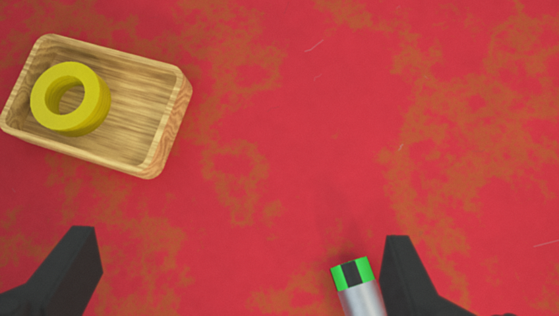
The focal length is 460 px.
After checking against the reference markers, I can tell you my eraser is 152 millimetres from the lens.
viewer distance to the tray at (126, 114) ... 359 millimetres
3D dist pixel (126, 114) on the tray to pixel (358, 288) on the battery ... 215 millimetres
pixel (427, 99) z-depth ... 338 millimetres
